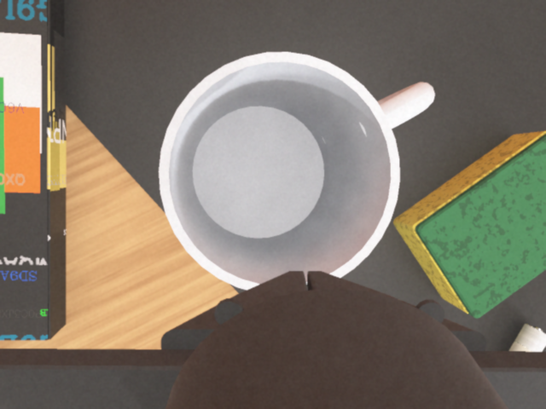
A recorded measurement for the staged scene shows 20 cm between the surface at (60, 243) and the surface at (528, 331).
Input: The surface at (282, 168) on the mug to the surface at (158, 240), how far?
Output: about 6 cm
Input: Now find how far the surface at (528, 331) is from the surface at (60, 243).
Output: 20 cm
